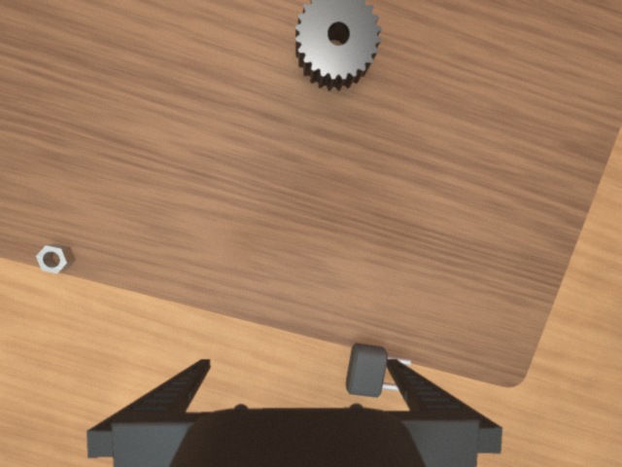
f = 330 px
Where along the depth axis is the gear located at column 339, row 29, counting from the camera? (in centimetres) 19
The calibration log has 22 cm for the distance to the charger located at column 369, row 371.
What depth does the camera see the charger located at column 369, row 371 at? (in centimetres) 22
